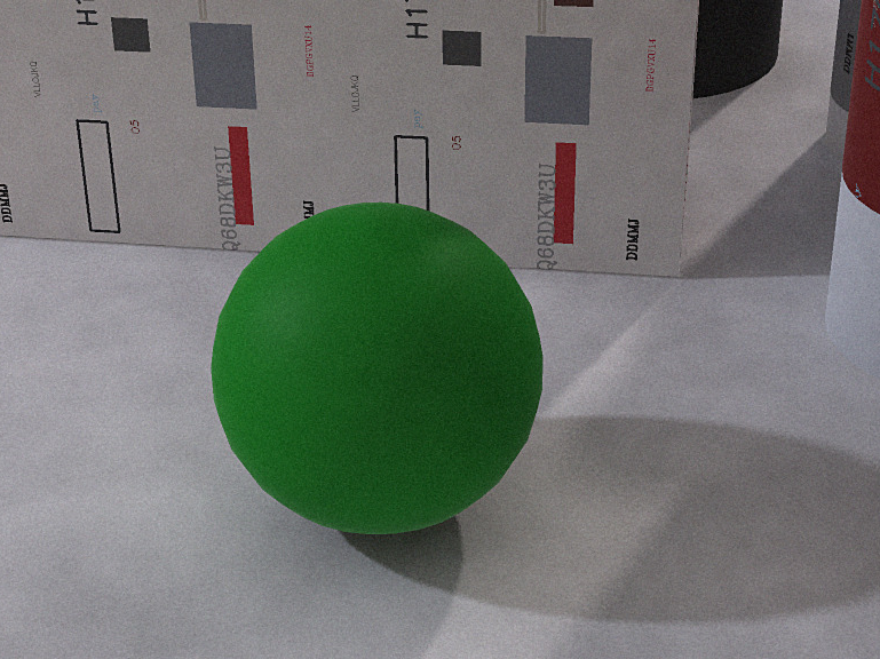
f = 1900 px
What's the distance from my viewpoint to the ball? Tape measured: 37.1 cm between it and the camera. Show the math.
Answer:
Depth ≈ 37.1 cm (from the question)
There's nothing to calculate: the depth is 37.1 cm.
